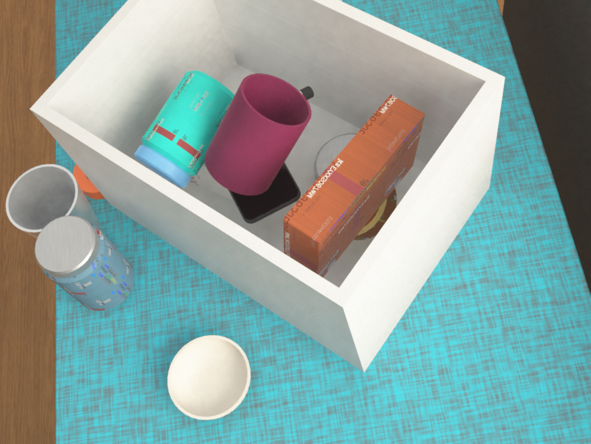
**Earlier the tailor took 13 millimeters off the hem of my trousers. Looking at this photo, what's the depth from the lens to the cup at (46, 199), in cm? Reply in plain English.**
It's about 94.1 cm away.

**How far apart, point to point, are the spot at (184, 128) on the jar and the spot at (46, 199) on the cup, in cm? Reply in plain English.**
My estimate is 23.2 cm.

